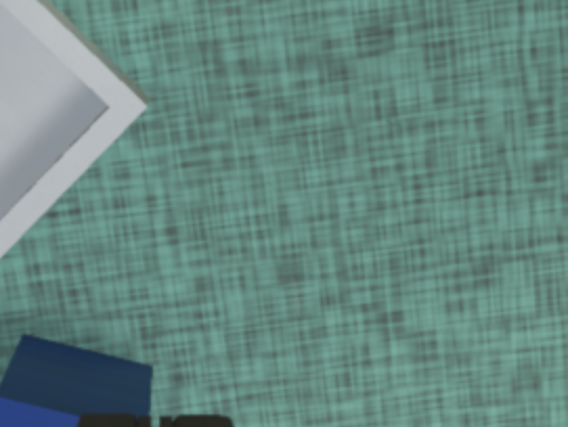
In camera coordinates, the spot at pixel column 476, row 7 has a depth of 214mm.
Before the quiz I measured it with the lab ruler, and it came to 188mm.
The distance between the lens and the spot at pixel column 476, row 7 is 188mm.
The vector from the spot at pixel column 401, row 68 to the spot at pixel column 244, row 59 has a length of 35mm.
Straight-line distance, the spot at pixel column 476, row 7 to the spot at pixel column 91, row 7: 84mm.
